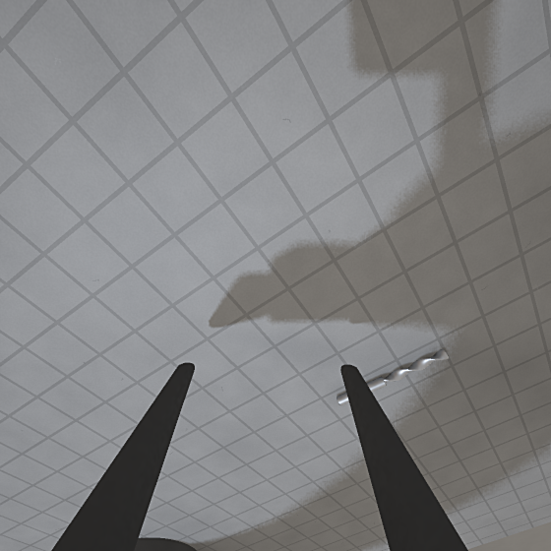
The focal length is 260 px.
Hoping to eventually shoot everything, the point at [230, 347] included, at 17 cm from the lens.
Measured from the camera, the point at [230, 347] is 14.4 cm away.
